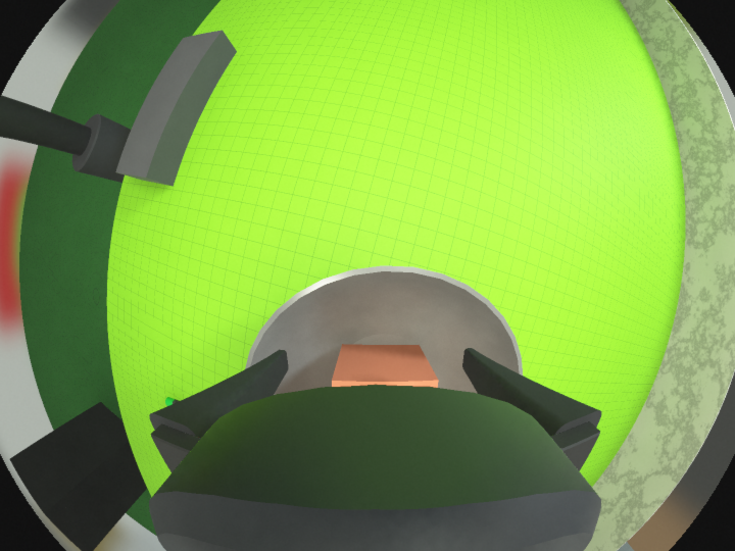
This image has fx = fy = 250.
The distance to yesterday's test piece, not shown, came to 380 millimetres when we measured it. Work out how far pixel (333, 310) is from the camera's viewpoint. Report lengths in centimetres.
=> I'd estimate 17.2 cm.
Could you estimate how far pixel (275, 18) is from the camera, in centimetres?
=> That's 17 cm.
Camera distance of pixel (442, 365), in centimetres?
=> Depth: 19.3 cm.
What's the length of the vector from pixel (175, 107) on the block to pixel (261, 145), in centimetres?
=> ~9.8 cm
